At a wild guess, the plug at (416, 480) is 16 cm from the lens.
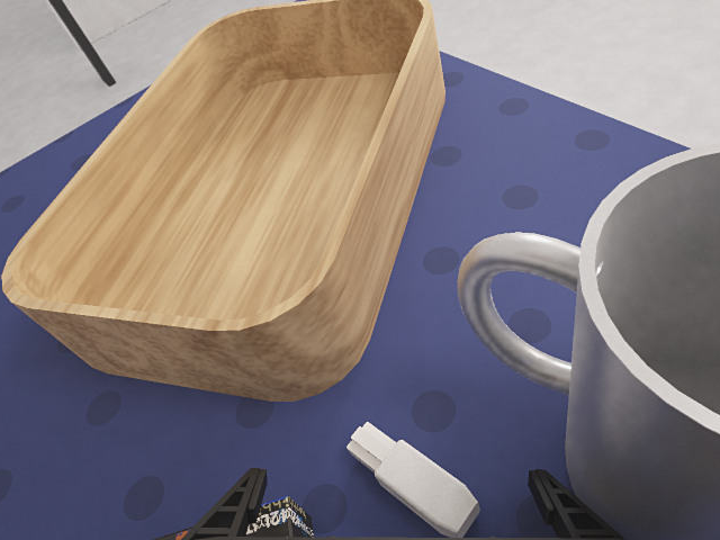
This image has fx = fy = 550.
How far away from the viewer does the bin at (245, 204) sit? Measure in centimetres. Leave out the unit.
30.3
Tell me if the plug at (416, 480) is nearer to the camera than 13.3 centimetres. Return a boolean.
False
